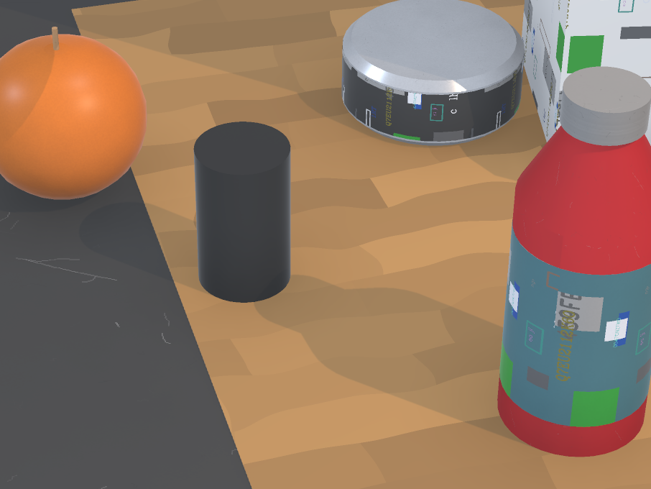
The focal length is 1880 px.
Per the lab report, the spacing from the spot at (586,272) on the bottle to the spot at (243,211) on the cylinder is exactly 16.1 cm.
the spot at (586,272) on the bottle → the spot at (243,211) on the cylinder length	16.1 cm.
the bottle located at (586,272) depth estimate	66.8 cm.
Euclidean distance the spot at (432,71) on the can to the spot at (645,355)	22.3 cm.
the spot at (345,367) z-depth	76 cm.
